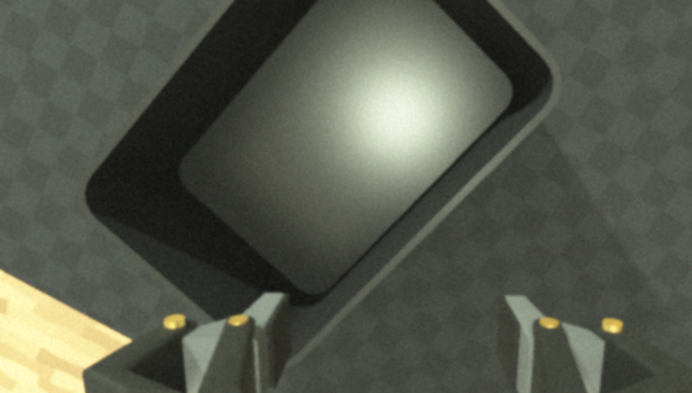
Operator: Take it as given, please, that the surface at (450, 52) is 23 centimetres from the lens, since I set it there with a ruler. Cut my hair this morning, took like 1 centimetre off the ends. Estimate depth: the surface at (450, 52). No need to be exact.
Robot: 23 centimetres, as you mentioned.
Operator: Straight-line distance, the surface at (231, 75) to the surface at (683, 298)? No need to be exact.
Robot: I get 24 centimetres.
